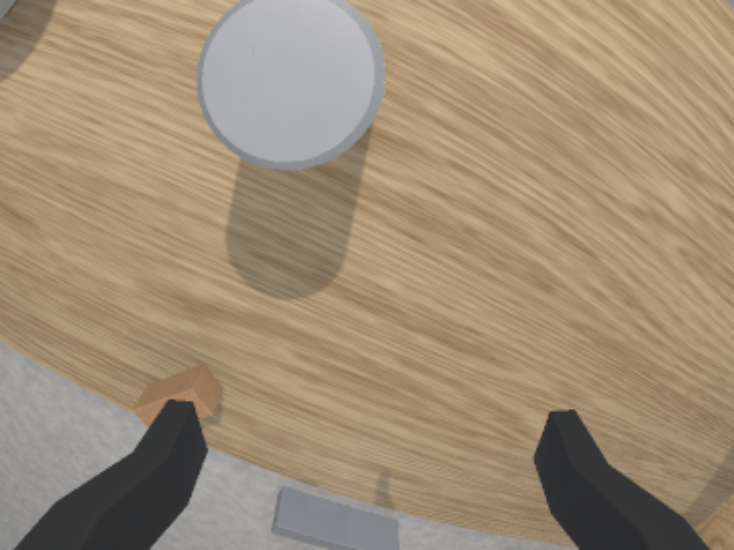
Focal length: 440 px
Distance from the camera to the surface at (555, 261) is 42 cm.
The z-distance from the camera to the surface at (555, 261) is 42 cm.
